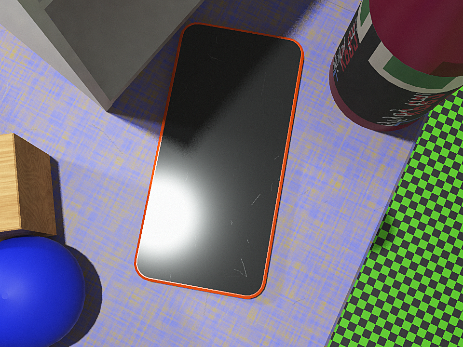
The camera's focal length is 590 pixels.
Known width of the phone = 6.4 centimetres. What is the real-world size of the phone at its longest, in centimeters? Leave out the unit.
13.2
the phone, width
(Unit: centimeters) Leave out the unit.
6.4
